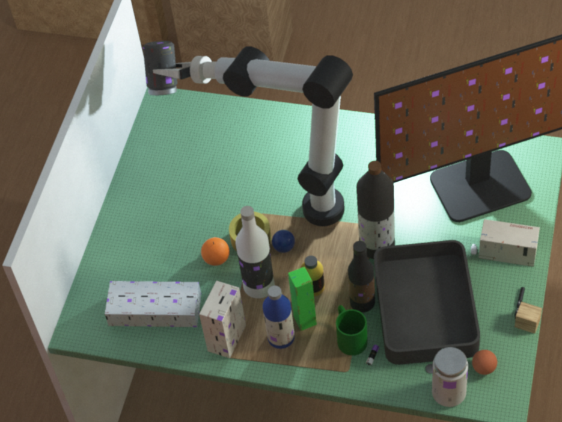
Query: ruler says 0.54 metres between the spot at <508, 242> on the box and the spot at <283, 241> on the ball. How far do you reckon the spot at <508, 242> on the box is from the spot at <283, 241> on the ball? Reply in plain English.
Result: The stated value is 0.54 metres.
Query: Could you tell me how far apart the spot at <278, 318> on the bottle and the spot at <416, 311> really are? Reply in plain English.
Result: It comes to 0.35 metres.
